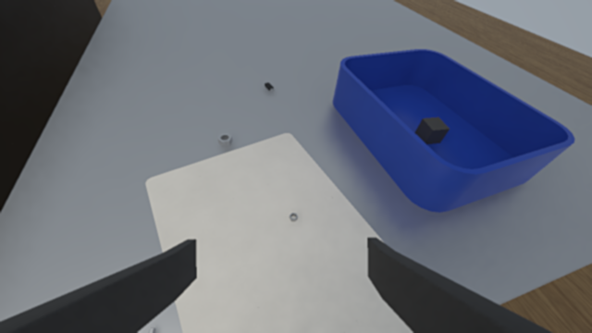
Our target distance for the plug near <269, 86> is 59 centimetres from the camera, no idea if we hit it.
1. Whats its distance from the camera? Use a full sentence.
The plug near <269, 86> sits 50.9 centimetres from the camera.
